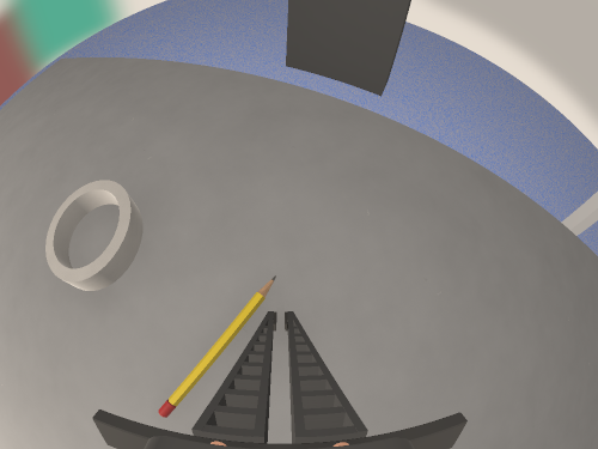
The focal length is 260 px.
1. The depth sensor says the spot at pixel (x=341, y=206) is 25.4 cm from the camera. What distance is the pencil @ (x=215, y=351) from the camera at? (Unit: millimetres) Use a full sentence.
Along the camera's viewing axis, the pencil @ (x=215, y=351) is 170 millimeters out.
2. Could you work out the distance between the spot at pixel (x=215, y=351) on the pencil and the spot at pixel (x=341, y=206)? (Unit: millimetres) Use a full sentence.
The direct distance between the spot at pixel (x=215, y=351) on the pencil and the spot at pixel (x=341, y=206) works out to 176 millimeters.
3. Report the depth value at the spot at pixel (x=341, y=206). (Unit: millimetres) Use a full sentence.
Along the camera's viewing axis, the spot at pixel (x=341, y=206) is 254 millimeters out.
